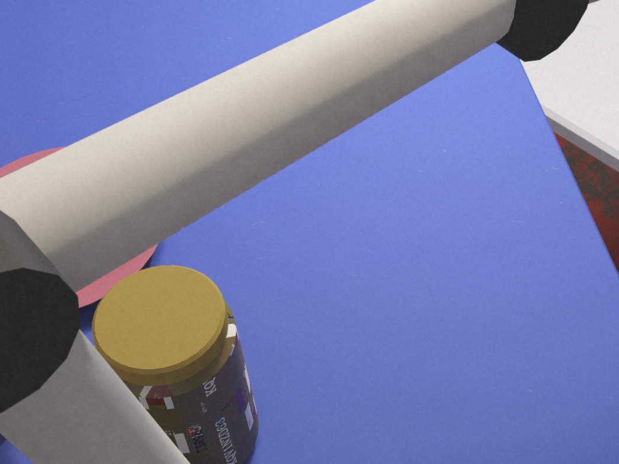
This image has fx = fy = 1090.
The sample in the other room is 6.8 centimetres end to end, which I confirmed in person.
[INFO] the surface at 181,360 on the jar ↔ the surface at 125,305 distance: 5.1 centimetres
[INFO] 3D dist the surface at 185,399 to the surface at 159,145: 27 centimetres
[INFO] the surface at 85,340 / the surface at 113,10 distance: 68.9 centimetres
